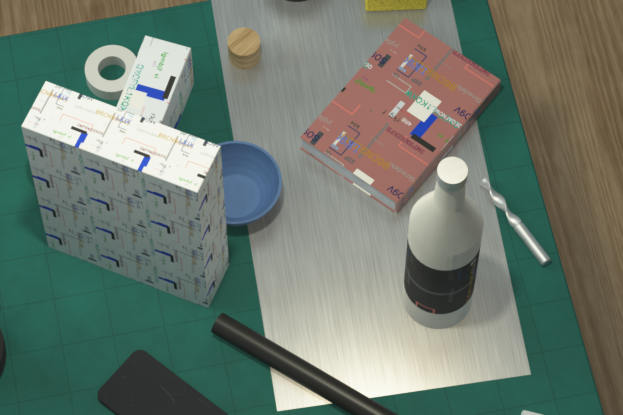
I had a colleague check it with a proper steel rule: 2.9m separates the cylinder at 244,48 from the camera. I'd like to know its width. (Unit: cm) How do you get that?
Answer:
Depth = 290.0 cm (given)
Endpoints: (228, 49), (260, 48)
Size in pixels = √((260 - 228)² + (49 - 48)²) = 32 px
Focal length ≈ 2350 px
Real size = depth · size in pixels / focal length = 290.0 · 32 / 2350 = 3.9 cm
